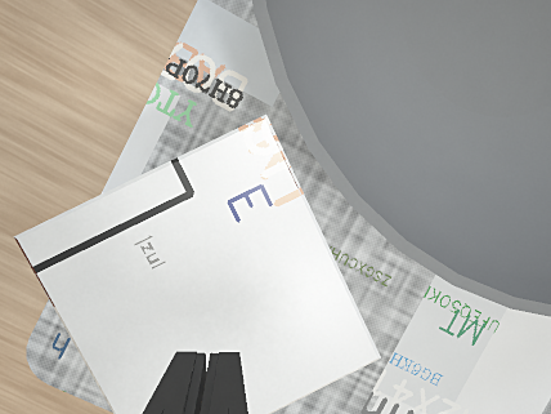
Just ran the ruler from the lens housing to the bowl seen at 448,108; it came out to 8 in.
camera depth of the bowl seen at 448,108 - 8 in
